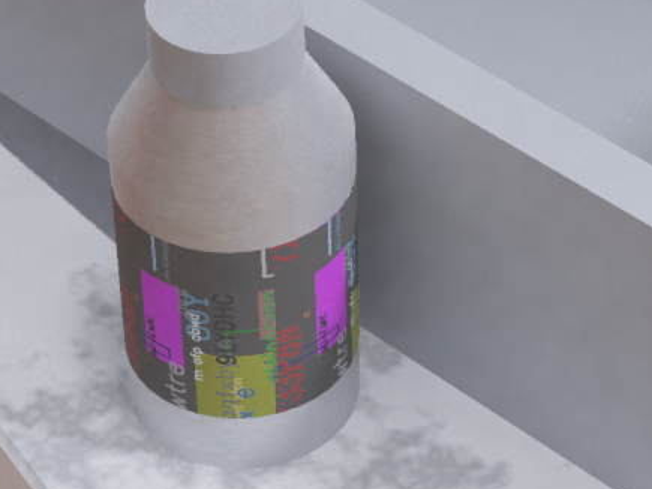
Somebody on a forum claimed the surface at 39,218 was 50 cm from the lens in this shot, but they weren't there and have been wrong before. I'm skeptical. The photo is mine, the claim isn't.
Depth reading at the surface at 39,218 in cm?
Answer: ~69.8 cm
